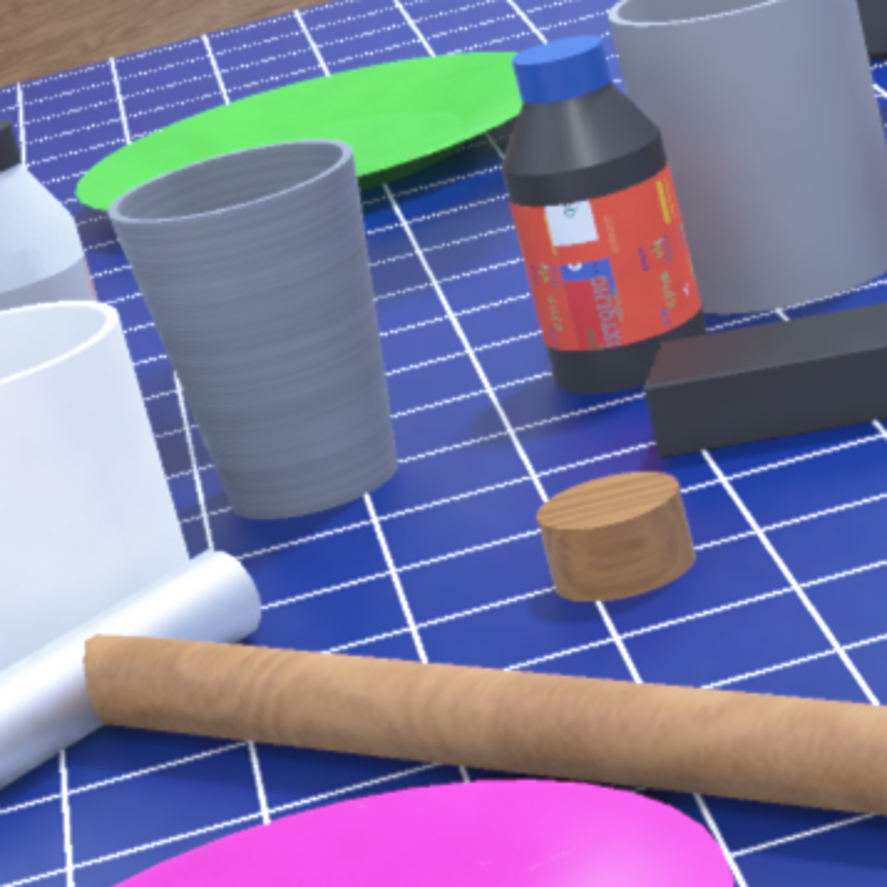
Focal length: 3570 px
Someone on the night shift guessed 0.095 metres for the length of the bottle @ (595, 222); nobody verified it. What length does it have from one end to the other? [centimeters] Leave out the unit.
11.3
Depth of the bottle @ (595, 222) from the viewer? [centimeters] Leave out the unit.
113.2
